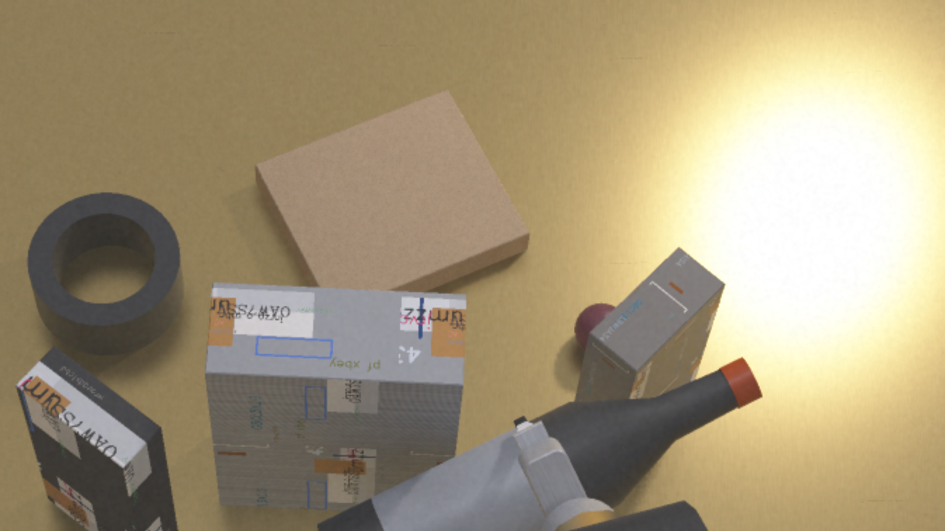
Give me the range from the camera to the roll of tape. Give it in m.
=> 1.72 metres
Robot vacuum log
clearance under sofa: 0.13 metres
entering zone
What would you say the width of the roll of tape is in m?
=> 0.11 metres
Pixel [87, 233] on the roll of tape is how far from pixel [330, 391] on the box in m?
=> 0.33 metres
